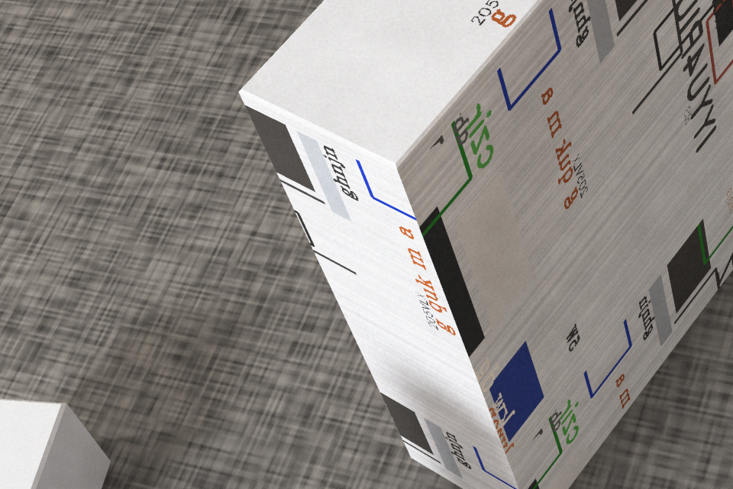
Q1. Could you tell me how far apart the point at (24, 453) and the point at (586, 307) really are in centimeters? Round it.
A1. approx. 22 cm

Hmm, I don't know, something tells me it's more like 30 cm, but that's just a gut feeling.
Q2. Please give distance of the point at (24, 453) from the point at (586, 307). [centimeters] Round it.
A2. approx. 22 cm

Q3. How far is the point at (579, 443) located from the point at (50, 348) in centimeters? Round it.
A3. approx. 24 cm

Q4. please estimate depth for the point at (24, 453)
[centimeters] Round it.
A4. approx. 63 cm

